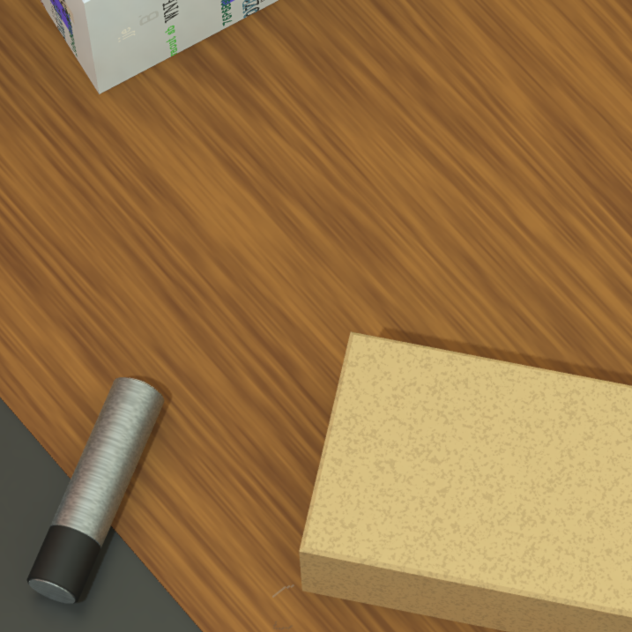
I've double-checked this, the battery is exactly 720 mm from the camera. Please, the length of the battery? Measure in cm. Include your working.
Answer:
Depth ~ 72.0 cm (as stated)
Edge pixels: (49, 598), (143, 381)
Size in pixels = sqrt((143 - 49)**2 + (598 - 381)**2) = 236 px
Focal length ~ 3800 px
True size = depth * size in pixels / focal length = 72.0 * 236 / 3800 = 4.5 cm
